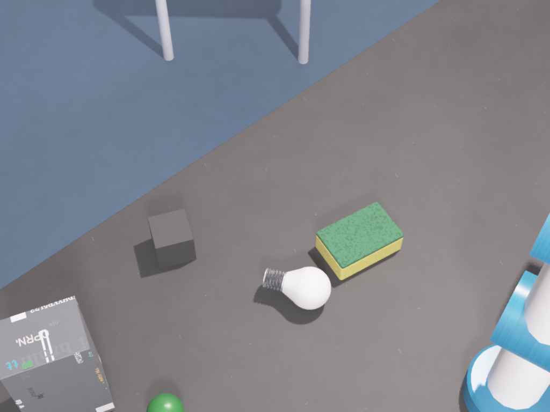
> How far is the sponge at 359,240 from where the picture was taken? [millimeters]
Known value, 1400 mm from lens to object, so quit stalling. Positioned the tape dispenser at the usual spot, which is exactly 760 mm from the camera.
1400 mm
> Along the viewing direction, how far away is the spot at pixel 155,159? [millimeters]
Approx. 2836 mm
